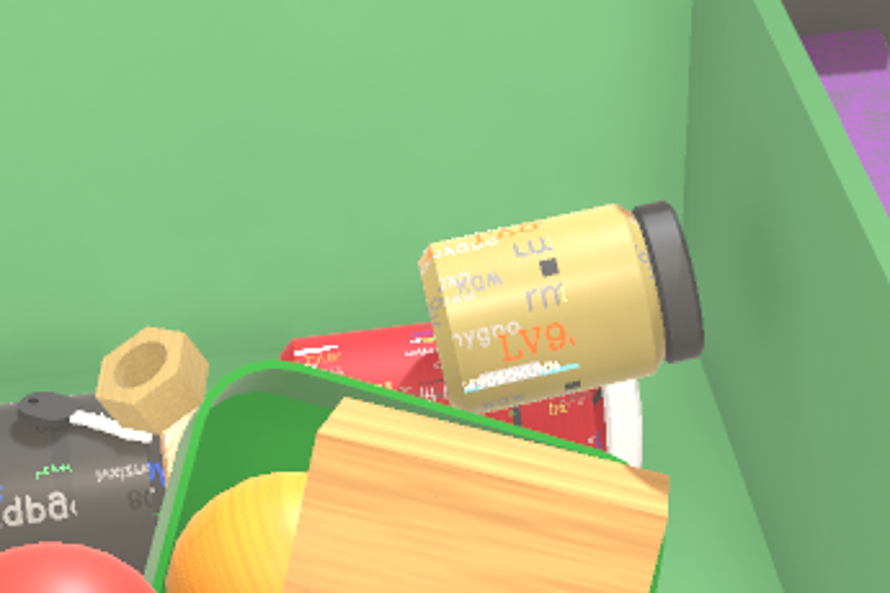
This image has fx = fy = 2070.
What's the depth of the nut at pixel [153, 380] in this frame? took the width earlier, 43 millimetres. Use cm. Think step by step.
Physical span = 4.3 cm (from the question)
Endpoints: (112, 413), (194, 347)
Span in pixels = √((194 − 112)² + (413 − 347)²) = 105 px
Distance = focal length × physical span / span in pixels = 2070 × 4.3 / 105 = 84.8 cm
